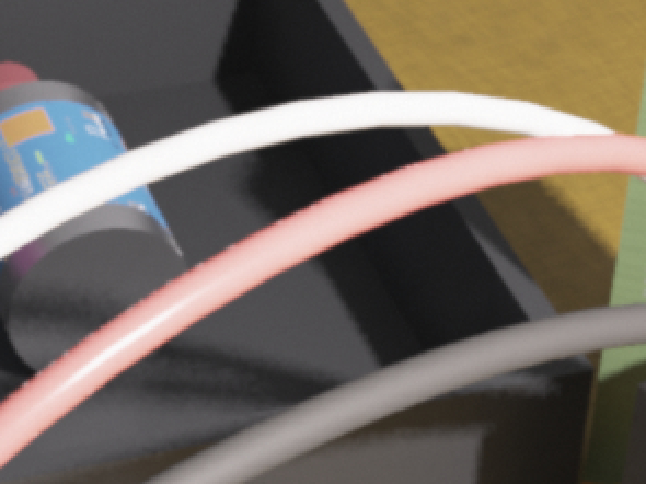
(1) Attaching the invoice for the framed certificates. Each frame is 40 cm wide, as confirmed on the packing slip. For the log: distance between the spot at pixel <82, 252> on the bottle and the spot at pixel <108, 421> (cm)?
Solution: 6 cm
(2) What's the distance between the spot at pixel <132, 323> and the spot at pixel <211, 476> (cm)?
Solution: 8.1 cm
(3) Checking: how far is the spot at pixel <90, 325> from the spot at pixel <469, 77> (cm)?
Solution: 25.2 cm
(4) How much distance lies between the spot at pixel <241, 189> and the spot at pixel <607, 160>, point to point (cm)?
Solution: 44.1 cm
